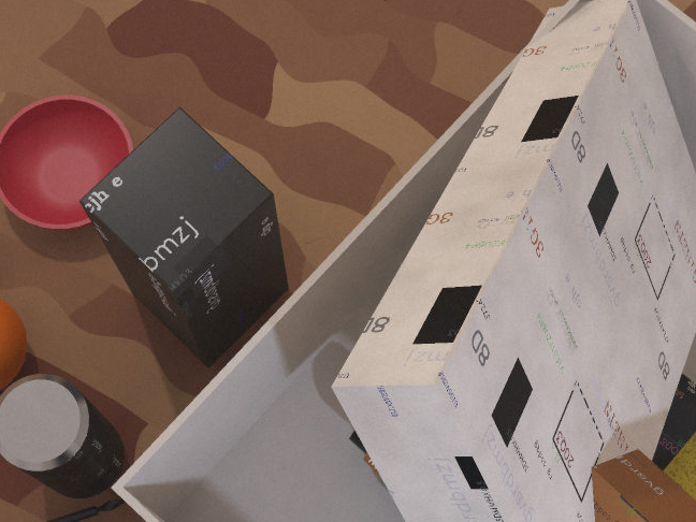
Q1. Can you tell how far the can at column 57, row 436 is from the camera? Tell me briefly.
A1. Around 763 millimeters.

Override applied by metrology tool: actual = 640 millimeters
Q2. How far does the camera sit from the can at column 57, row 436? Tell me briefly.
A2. It's 640 millimeters, as stated.

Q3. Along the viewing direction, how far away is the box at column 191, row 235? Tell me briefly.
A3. It's 614 millimeters away.

